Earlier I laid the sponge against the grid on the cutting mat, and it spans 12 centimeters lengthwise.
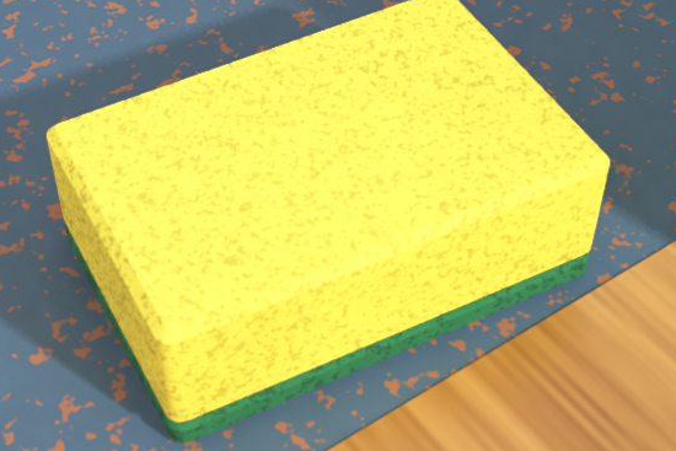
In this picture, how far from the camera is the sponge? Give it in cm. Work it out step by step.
Physical span = 12.0 cm, as given
Opposite edges: (96, 294), (553, 100)
Apparent span = sqrt((553 - 96)^2 + (294 - 100)^2) = 496 px
Focal length: about 1350 px
Distance = focal length * physical span / apparent span = 1350 * 12.0 / 496 = 32.7 cm
